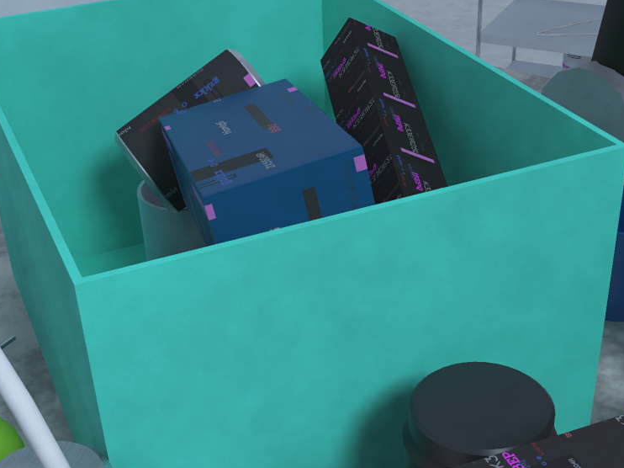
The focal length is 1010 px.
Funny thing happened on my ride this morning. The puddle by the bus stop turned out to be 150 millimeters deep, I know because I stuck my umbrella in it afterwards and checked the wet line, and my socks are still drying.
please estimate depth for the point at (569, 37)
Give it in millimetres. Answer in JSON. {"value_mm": 1979}
